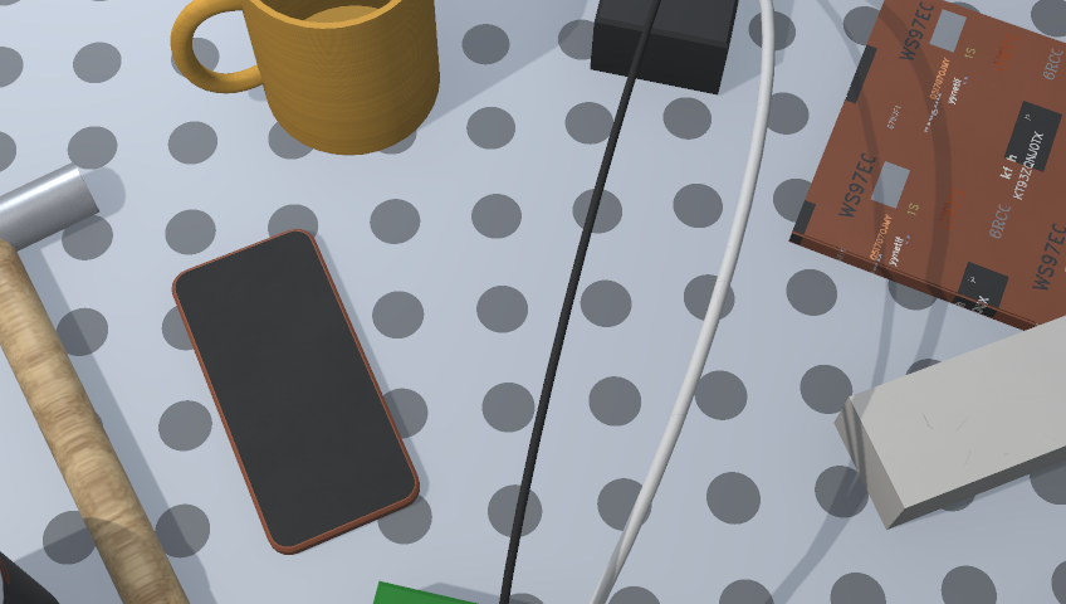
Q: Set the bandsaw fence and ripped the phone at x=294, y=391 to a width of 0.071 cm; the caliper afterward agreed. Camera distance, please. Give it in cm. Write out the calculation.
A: 0.071 cm can't be right, so I'll go by the picture.
Actual span ≈ 7.1 cm
Edge pixels: (221, 419), (367, 361)
Span in pixels = √((367 − 221)² + (419 − 361)²) = 157 px
Focal length ≈ 1530 px
Distance from the camera = focal length × actual span / span in pixels = 1530 × 7.1 / 157 = 69.2 cm
